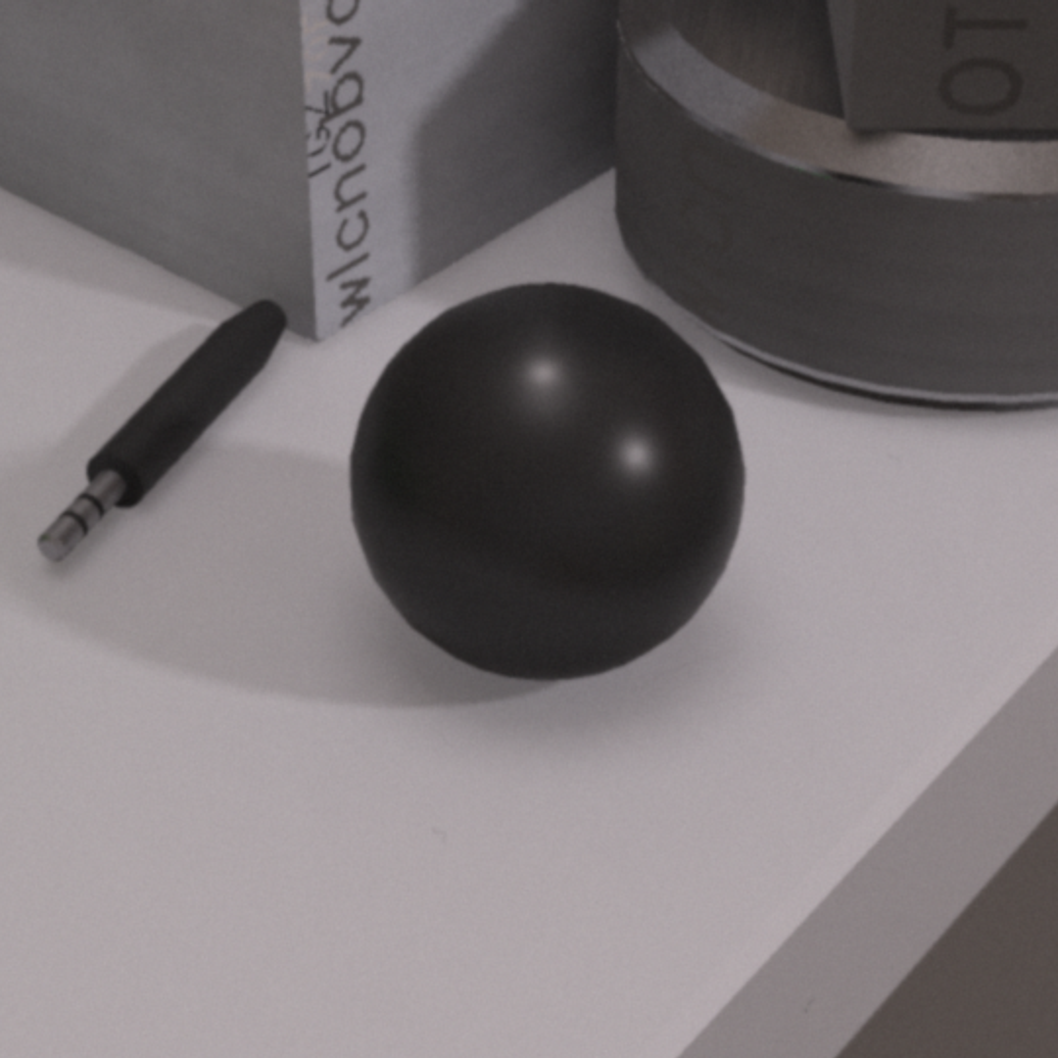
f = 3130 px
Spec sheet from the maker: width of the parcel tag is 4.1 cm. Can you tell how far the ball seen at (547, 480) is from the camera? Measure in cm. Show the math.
Physical span: about 3.8 cm
Endpoints: (351, 481), (743, 481)
Span in pixels = 743 - 351 = 392 px
Depth = focal length * physical span / span in pixels = 3130 * 3.8 / 392 = 30.3 cm
